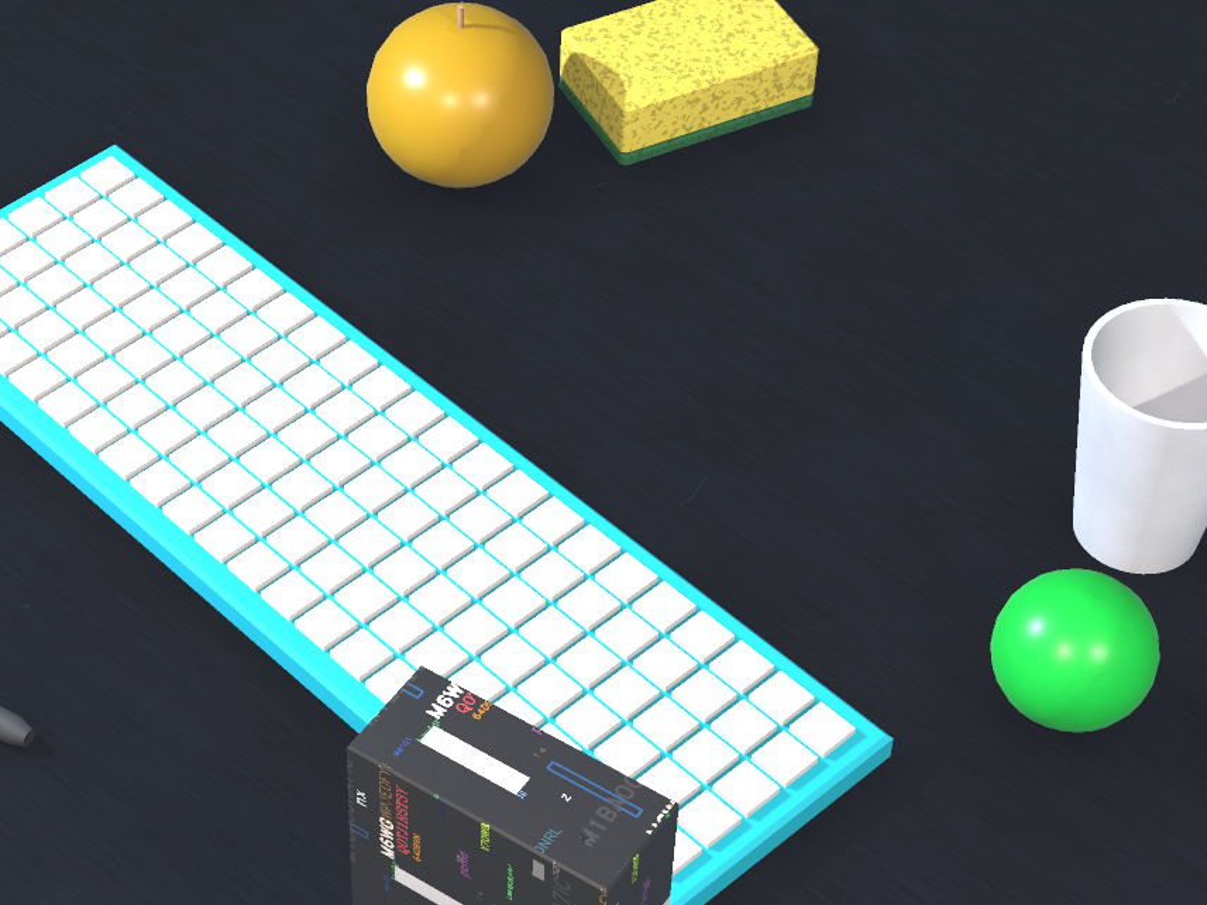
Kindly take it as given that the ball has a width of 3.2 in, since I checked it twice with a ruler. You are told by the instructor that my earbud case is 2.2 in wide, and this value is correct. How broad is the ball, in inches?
3.2 in

